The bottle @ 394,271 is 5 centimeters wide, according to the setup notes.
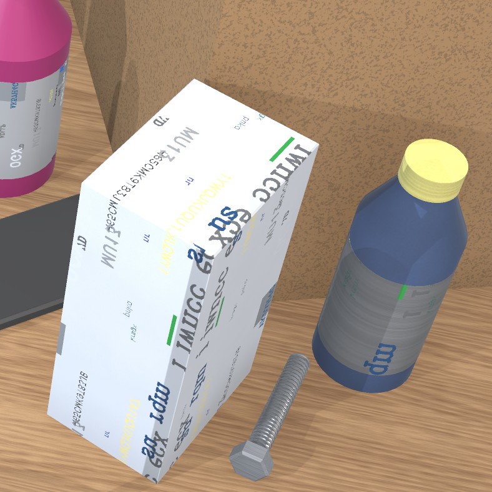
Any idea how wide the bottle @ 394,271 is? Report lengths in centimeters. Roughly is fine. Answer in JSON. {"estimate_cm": 5}
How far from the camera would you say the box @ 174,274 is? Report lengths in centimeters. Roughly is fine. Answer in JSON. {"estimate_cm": 58}
